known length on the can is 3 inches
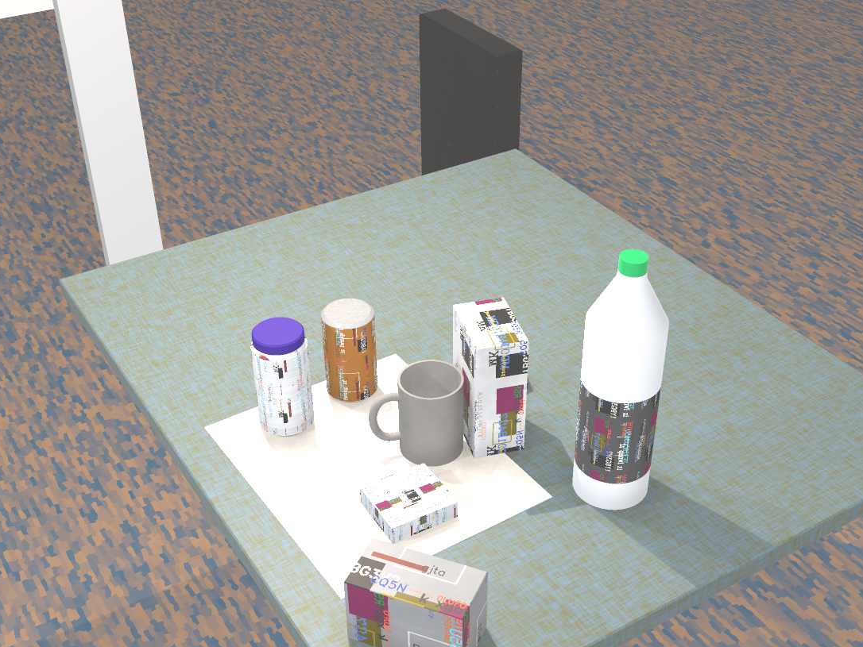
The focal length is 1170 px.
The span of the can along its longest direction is 3 inches.
